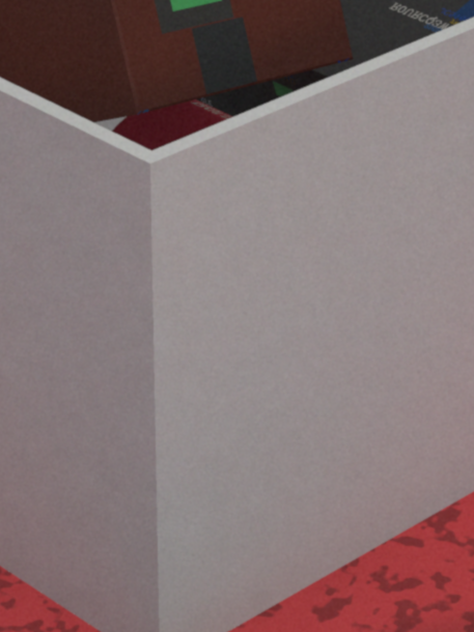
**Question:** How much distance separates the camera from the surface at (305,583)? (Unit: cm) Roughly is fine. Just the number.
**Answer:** 87

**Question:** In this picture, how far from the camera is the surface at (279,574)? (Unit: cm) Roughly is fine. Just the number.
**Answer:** 86

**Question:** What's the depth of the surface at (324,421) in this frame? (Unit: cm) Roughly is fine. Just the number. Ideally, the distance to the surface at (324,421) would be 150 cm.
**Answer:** 85

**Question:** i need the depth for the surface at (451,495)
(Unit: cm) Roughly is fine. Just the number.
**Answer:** 91

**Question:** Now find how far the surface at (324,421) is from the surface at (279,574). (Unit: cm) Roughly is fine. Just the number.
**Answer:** 5

